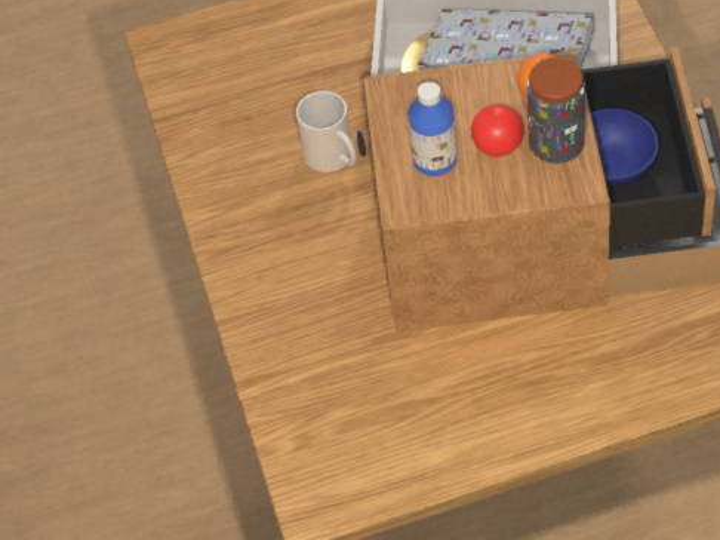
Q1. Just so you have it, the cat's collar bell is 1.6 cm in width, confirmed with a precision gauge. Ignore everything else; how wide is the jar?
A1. roughly 7 cm

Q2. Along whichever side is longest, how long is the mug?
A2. roughly 12 cm

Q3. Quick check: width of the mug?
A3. roughly 7 cm

